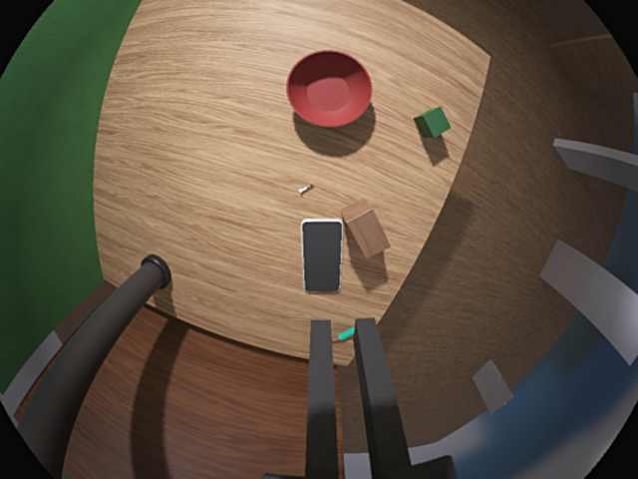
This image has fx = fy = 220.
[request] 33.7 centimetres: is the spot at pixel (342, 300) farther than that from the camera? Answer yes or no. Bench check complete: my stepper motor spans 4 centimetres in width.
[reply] yes
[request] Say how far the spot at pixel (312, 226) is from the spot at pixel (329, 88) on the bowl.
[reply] approximately 24.4 centimetres
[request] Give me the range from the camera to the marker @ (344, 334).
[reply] approximately 49.9 centimetres
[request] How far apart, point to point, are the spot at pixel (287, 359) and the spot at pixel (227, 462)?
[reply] approximately 38.4 centimetres
